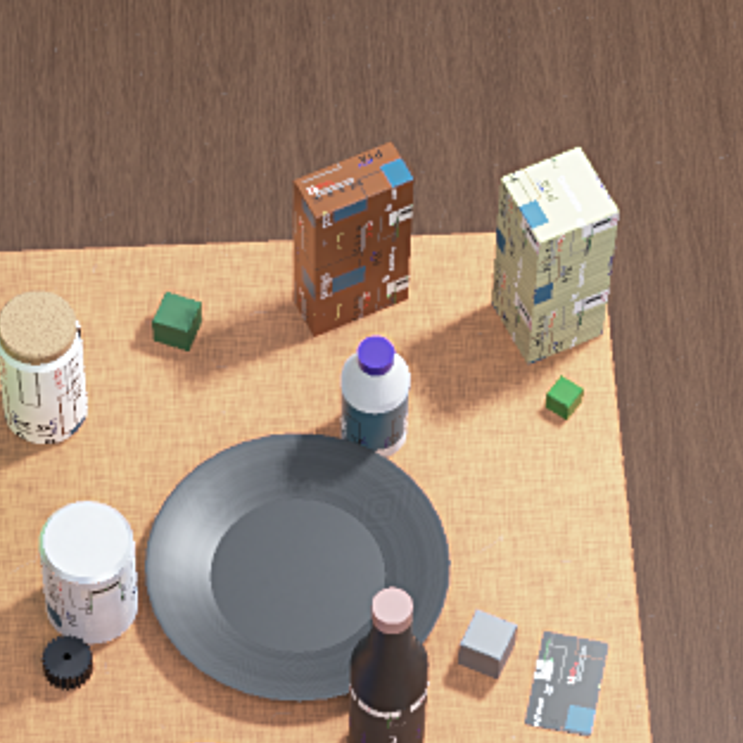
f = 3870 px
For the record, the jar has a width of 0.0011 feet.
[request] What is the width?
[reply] I think there's been a mix-up: it looks like 0.2 feet, not 0.0011 feet.
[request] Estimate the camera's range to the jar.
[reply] 10.1 feet
